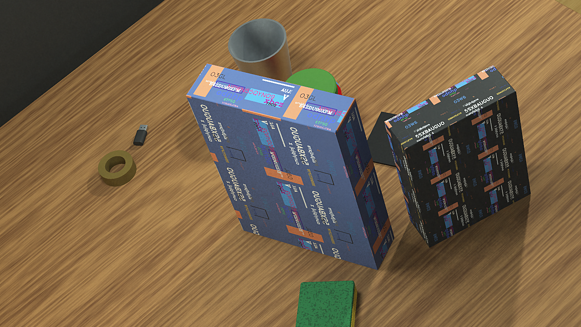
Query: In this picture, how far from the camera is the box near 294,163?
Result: Roughly 1.72 metres.
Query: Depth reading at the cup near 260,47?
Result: Depth: 2.07 metres.
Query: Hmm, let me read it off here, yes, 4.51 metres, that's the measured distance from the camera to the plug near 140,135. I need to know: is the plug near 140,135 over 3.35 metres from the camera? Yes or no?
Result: yes
